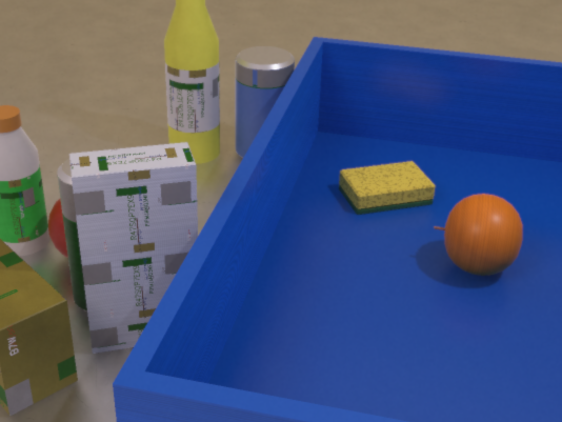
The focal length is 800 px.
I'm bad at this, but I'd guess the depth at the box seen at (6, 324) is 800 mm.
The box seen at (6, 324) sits 557 mm from the camera.
